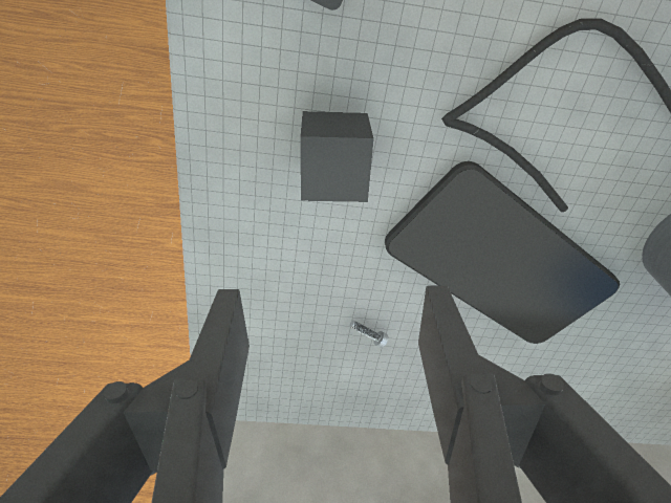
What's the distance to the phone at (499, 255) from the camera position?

29.2 centimetres.

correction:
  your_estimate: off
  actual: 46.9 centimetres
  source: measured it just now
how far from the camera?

46.9 centimetres.

